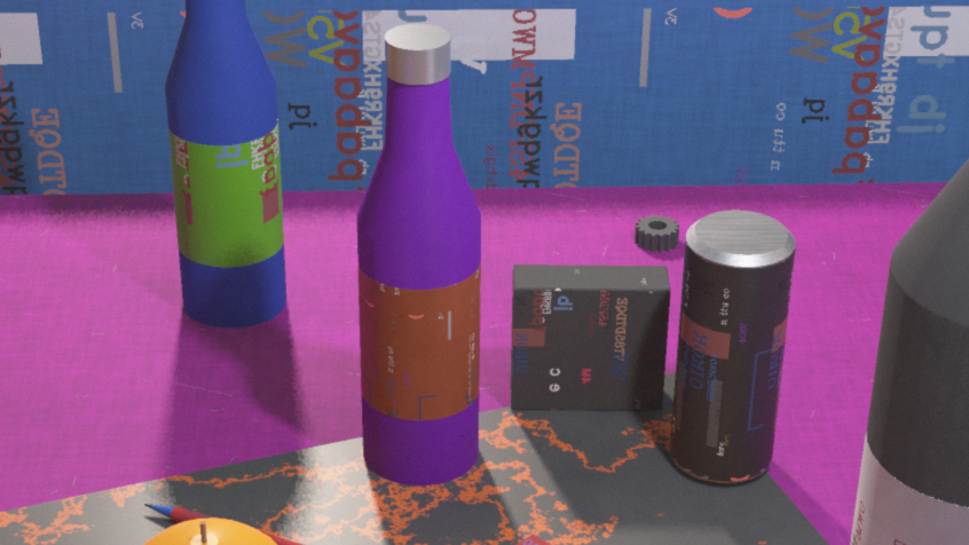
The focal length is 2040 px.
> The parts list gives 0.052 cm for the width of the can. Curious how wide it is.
I think there's been a mix-up: it looks like 0.052 m, not 0.052 cm.
